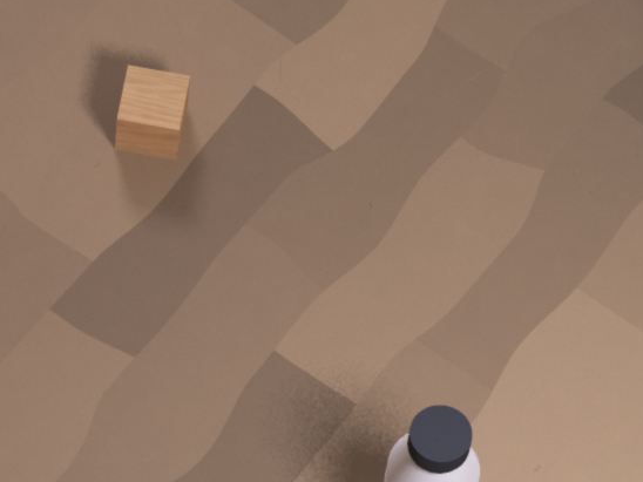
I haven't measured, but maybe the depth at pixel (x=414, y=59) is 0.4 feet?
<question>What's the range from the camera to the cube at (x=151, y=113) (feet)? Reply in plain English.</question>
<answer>Around 8.3 feet.</answer>
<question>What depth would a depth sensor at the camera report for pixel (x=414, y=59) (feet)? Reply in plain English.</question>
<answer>8.5 feet from the camera.</answer>
